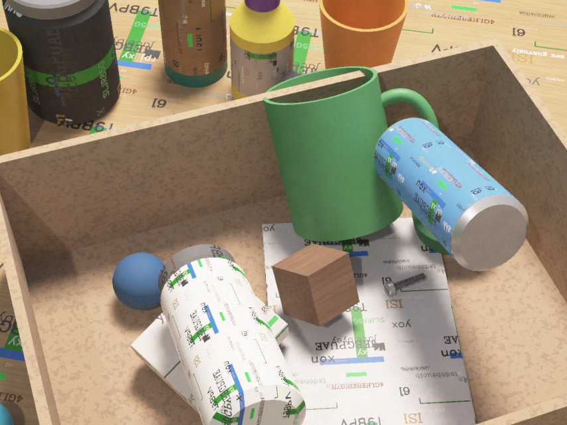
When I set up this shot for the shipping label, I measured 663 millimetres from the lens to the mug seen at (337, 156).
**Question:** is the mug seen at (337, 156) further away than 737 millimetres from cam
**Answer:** nope

